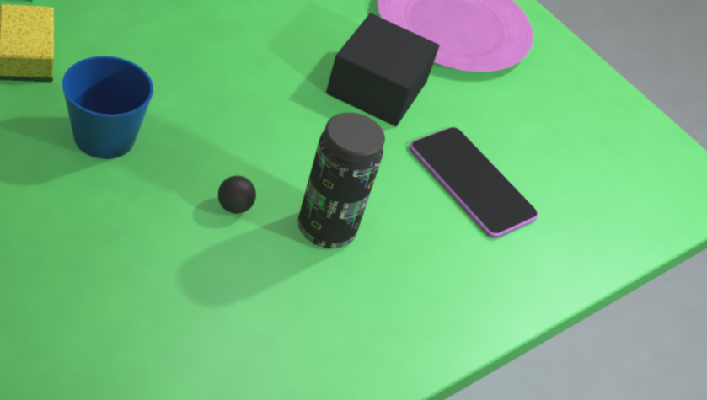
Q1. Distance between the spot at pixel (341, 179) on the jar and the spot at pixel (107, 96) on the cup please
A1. They're about 11.7 inches apart.

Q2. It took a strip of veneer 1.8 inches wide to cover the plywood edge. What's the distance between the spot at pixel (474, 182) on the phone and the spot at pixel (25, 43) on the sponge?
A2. approx 20.5 inches

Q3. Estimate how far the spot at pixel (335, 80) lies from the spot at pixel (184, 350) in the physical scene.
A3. It's about 16.2 inches.

